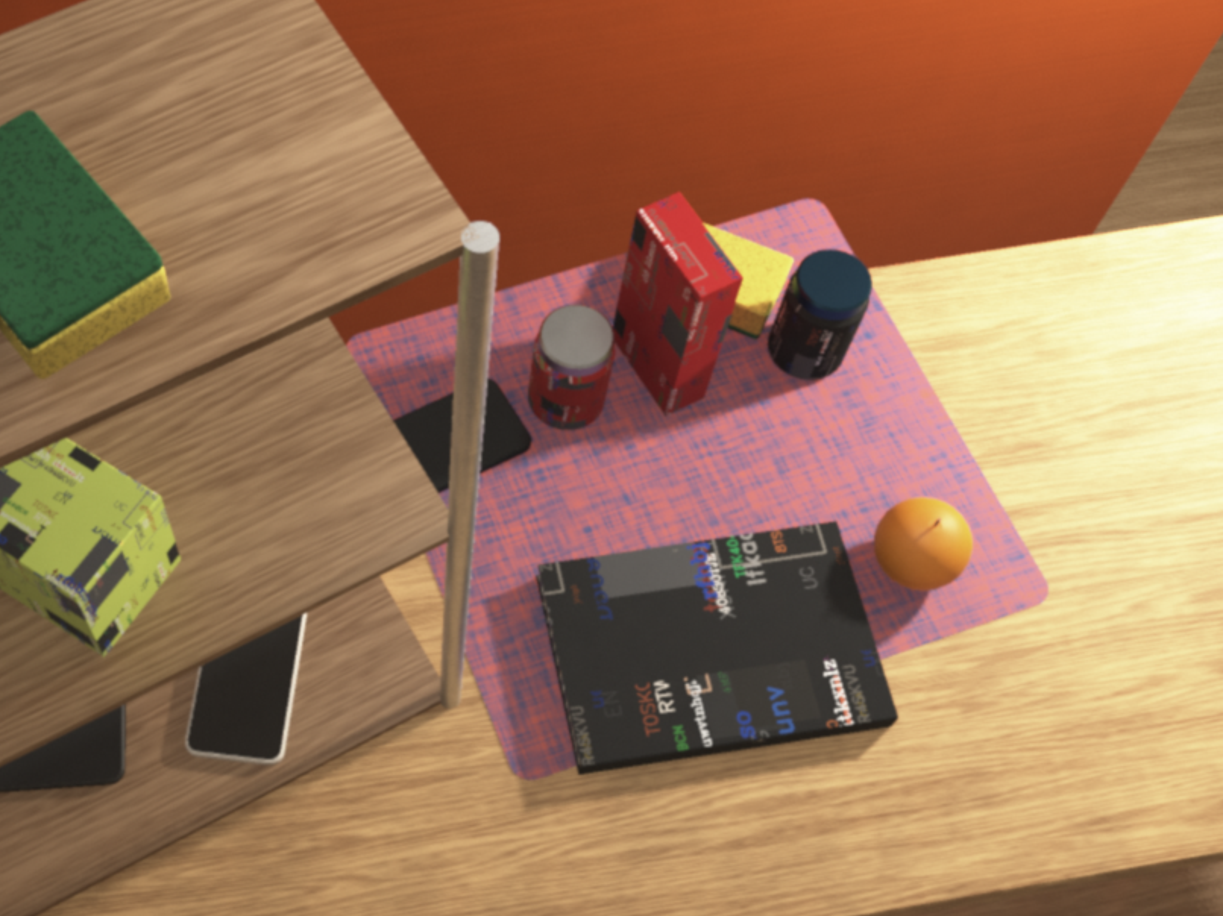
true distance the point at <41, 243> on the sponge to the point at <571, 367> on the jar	0.617 m.
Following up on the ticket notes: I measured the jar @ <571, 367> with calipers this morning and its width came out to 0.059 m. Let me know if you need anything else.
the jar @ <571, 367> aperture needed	0.059 m.
